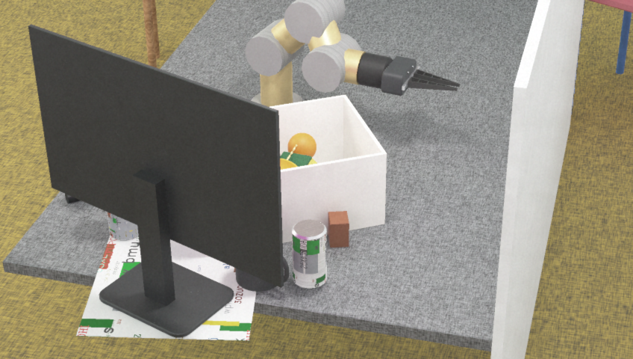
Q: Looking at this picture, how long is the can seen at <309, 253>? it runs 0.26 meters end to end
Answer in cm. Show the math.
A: Actual size ≈ 26.0 cm (given)
No estimate is needed, so the answer is 26.0 cm.
